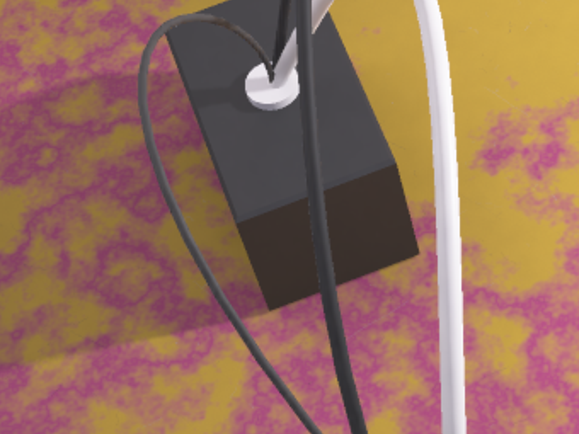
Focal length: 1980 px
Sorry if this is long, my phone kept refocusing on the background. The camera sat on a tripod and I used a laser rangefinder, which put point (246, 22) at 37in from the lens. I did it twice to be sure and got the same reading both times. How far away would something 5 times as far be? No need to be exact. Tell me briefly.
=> It works out to 185in.
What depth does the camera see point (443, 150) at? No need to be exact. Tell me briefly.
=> Depth: 26in.
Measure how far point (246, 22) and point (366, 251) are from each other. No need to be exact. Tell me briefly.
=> 5in
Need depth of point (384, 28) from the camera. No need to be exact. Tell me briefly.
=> Depth: 40in.
